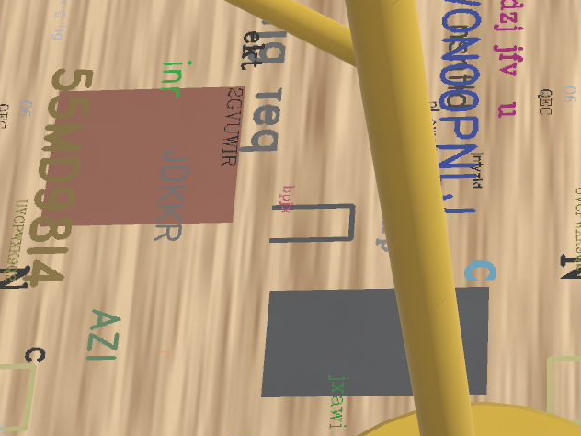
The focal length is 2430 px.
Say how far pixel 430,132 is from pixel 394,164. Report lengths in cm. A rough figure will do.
About 1 centimeter.
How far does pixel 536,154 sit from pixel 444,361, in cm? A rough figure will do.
It comes to 24 centimeters.
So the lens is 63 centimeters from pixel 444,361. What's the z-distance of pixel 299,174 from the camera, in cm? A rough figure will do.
That's 87 centimeters.
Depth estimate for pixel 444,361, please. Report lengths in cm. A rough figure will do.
From what you told me, 63 centimeters.
